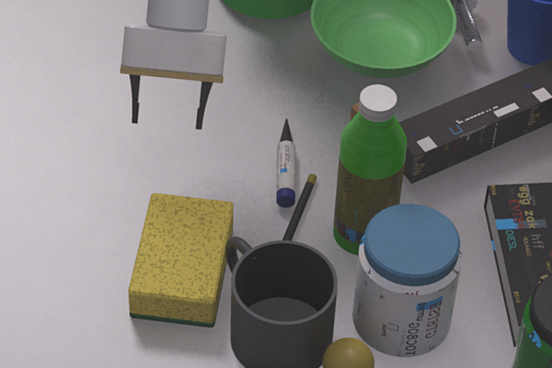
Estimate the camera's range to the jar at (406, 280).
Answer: 1.38 m
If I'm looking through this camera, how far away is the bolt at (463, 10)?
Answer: 1.7 m
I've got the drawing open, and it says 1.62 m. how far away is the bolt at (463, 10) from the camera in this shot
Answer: 1.62 m
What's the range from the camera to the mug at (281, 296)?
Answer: 1.42 m
